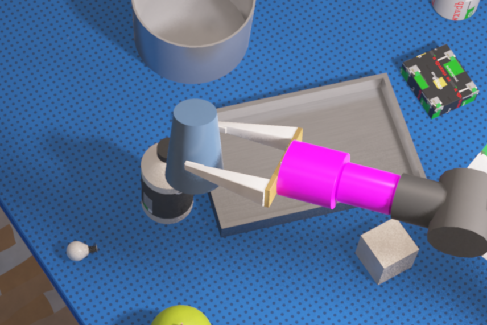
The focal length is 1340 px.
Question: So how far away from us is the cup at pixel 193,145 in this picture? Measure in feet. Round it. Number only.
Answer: 5

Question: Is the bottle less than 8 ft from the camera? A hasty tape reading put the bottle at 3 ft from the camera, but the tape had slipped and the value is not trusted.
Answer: Yep

